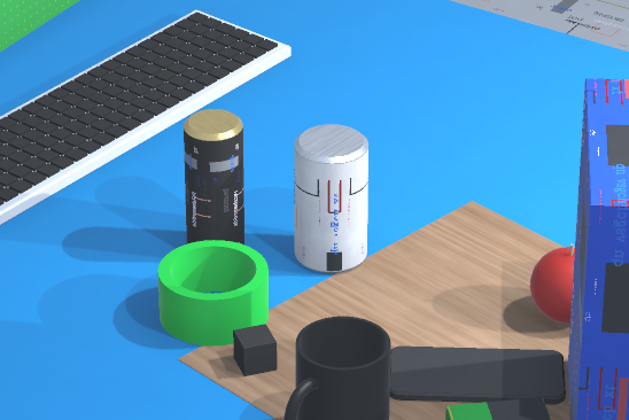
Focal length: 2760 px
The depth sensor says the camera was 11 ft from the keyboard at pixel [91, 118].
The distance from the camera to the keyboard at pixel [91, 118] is 11 ft.
